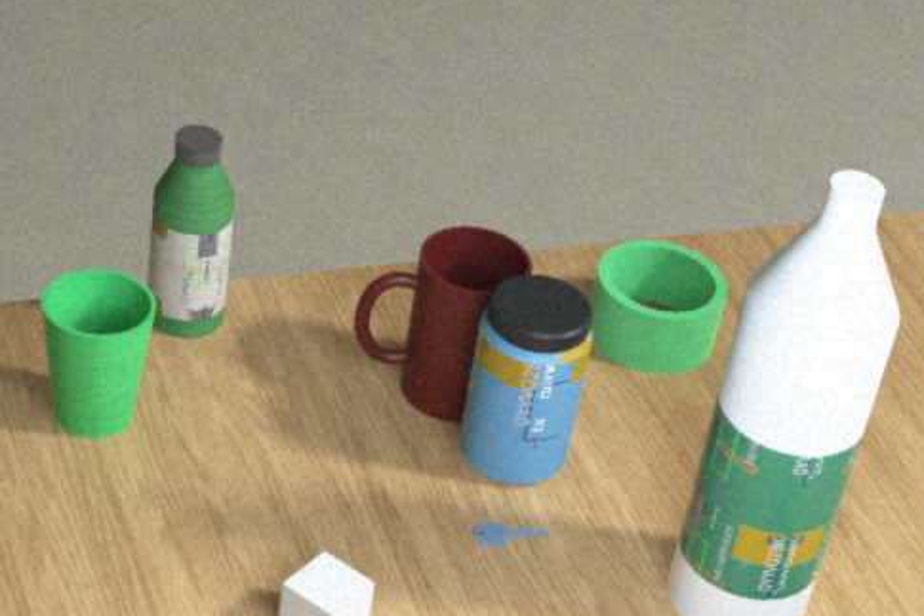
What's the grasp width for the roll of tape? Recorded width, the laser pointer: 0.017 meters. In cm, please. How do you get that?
Distance from the camera: about 159.0 cm
Edges: (593, 291), (717, 322)
Size in the image = sqrt((717 - 593)^2 + (322 - 291)^2) = 128 px
Focal length: about 2300 px
Physical size = distance from the camera * size in the image / focal length = 159.0 * 128 / 2300 = 8.8 cm
